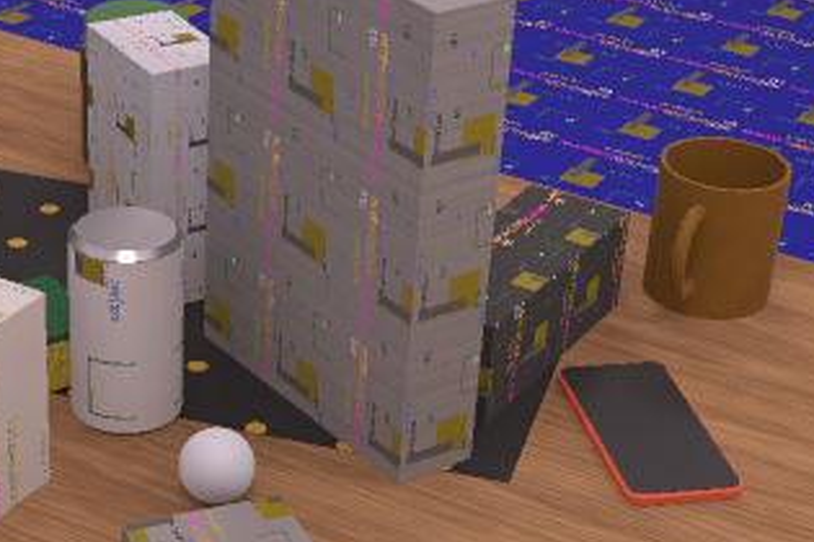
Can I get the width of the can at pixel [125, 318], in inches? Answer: Roughly 2.5 inches.
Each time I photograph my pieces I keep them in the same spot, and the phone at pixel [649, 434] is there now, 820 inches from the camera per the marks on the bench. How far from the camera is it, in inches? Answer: It looks closer to 49.2 inches, so I'd double-check that 820 inches.
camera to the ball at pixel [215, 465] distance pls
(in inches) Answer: Roughly 45.5 inches.
